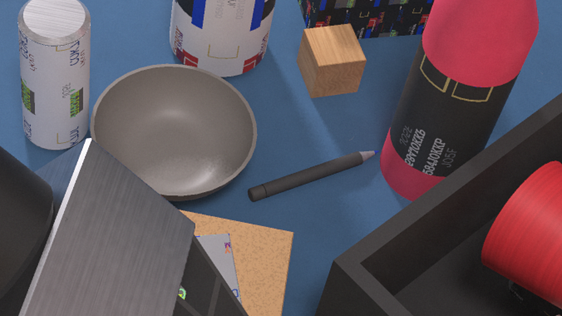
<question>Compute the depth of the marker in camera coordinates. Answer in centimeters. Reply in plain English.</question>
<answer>Relative to the camera, the marker sits at a depth of 91.3 cm.</answer>
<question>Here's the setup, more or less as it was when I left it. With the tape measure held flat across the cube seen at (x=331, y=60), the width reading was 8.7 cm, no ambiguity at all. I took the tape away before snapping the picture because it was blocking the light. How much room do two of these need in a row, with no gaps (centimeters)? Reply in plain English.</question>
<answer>That would be 17.4 cm.</answer>
